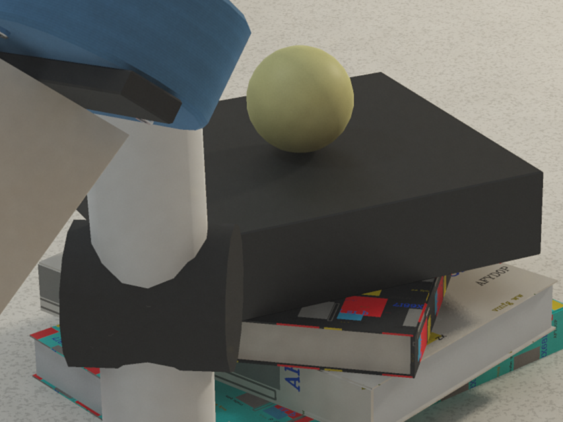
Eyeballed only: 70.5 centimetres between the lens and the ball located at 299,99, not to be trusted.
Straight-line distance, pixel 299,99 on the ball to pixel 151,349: 22.2 centimetres.
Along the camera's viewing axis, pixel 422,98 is 121.2 centimetres out.
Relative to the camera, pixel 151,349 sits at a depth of 92.6 centimetres.
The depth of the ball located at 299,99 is 110.3 centimetres.
